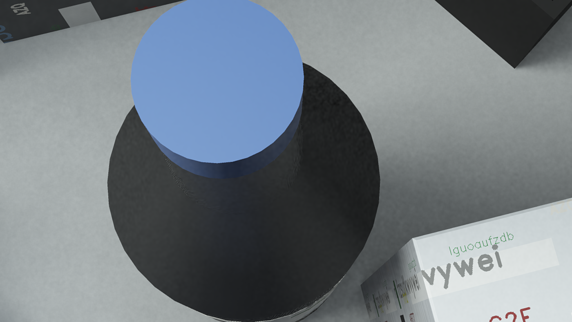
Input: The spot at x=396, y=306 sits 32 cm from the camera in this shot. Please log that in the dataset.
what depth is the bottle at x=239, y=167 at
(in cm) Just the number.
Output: 17
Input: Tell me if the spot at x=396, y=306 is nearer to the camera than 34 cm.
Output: Yes
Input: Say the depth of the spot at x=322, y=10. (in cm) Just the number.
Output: 45
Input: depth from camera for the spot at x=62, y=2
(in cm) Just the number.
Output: 42
